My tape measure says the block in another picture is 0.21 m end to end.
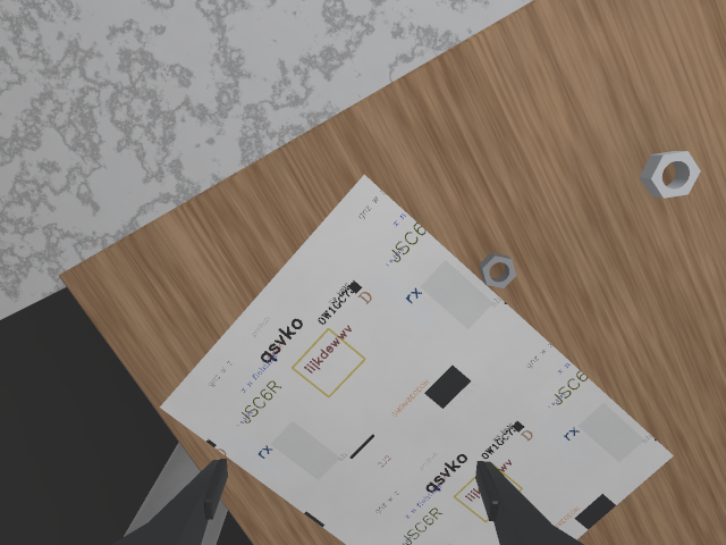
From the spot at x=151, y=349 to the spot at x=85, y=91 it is 0.992 m.
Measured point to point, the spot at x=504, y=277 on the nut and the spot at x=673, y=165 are 0.124 m apart.
